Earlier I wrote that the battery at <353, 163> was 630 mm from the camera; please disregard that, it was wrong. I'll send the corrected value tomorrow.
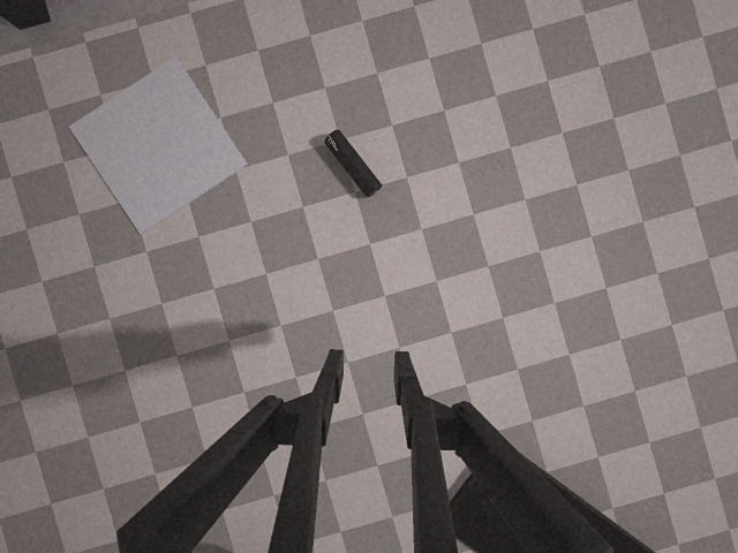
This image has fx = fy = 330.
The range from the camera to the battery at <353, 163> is 226 mm.
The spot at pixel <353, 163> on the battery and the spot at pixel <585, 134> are 174 mm apart.
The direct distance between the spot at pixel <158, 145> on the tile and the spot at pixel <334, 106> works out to 132 mm.
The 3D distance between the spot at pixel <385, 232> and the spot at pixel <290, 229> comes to 71 mm.
